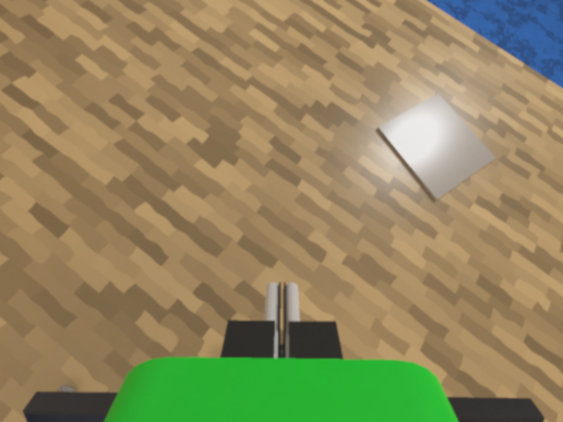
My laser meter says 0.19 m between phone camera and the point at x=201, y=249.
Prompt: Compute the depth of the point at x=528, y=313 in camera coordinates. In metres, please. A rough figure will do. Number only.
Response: 0.21

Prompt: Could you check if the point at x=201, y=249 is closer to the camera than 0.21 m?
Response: yes

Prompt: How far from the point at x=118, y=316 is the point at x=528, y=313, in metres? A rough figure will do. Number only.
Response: 0.23

